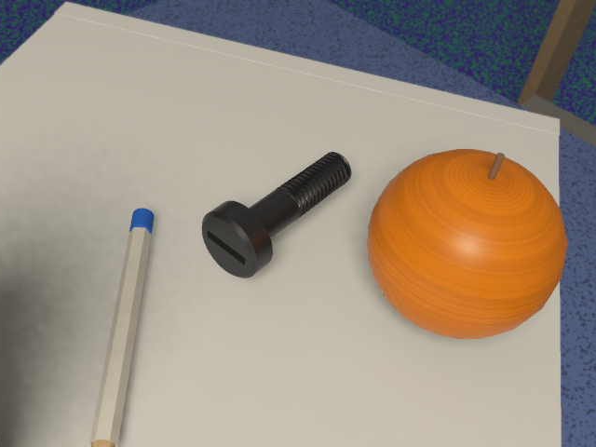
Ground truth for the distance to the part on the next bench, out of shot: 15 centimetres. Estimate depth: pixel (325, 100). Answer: Estimated at 37.6 centimetres.
